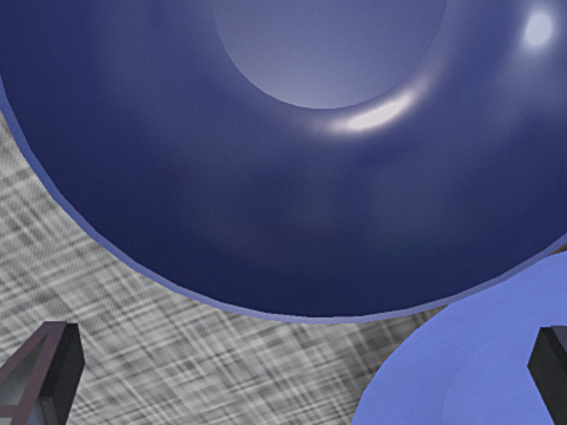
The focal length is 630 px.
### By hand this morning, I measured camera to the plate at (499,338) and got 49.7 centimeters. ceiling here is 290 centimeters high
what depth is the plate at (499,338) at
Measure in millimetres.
The scene depth at the plate at (499,338) is 497 millimetres.

